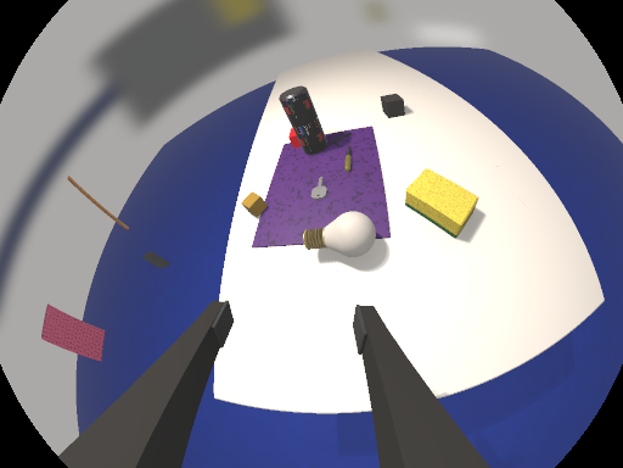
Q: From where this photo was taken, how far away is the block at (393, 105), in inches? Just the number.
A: 14.7
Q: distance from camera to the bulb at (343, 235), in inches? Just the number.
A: 8.7
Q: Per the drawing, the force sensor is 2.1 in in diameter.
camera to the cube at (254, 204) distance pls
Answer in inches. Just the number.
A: 13.4
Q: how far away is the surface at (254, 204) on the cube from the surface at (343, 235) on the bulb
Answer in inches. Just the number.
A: 7.2
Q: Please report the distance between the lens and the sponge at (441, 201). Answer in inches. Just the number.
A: 8.7
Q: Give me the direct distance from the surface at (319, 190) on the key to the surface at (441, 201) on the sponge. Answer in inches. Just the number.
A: 7.4
